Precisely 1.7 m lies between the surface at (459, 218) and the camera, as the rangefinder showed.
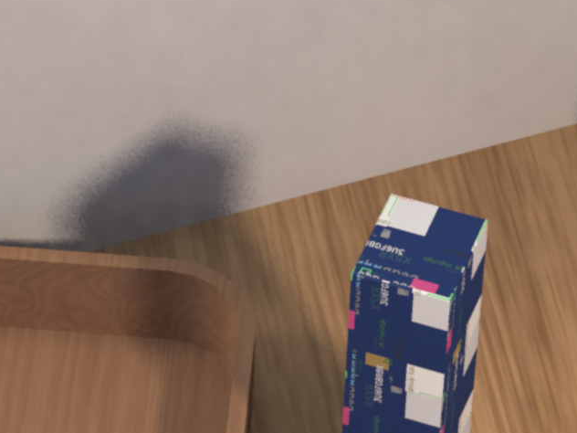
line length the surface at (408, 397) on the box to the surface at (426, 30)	0.26 m
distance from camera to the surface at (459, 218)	1.7 m
